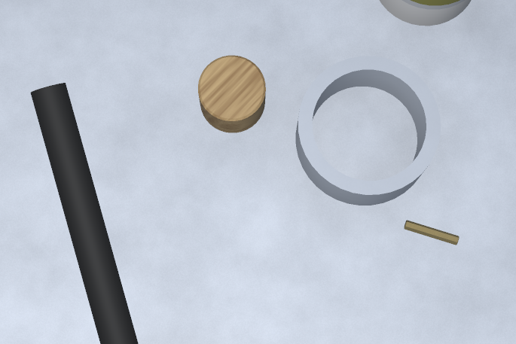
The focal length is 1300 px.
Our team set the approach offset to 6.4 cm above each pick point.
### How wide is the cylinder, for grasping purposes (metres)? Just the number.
0.045

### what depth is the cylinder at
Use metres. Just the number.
0.882

